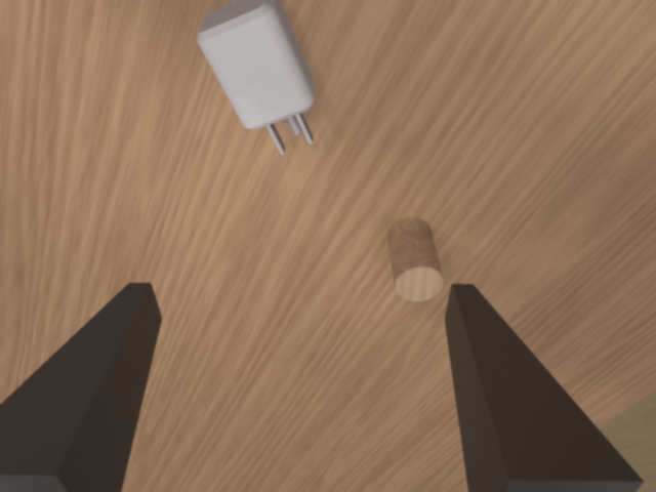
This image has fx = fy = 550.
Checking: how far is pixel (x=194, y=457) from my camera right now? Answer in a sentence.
I'd say 17 inches.

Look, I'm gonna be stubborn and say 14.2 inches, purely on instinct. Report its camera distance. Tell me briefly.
Roughly 17 inches from the viewpoint.

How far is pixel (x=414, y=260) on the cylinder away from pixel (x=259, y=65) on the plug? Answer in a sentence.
It comes to 4.4 inches.

